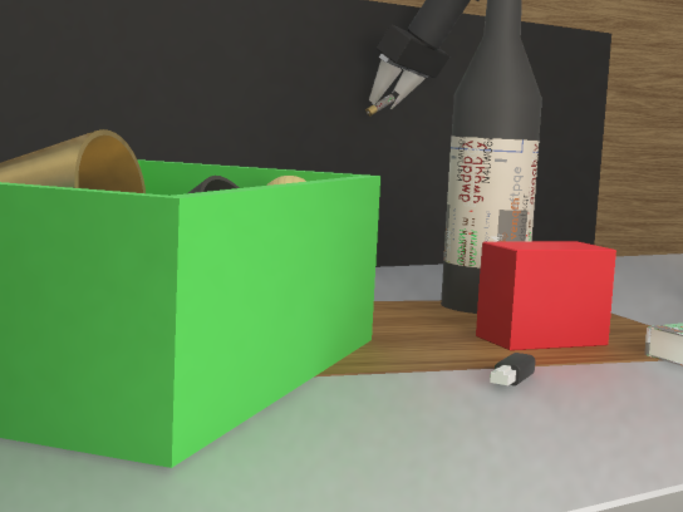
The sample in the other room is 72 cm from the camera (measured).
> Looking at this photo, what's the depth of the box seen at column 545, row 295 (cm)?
~71cm
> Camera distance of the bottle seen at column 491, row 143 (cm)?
~82.2cm
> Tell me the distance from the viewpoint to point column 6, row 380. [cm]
~46cm
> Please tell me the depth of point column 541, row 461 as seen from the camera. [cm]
~47.3cm
